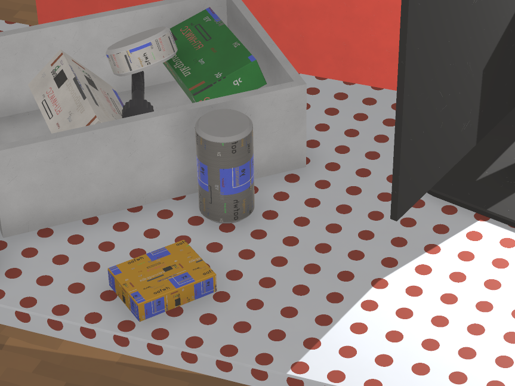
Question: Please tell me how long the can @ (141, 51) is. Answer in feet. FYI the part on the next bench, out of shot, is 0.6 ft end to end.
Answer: 0.3

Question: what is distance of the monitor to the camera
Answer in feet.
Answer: 5

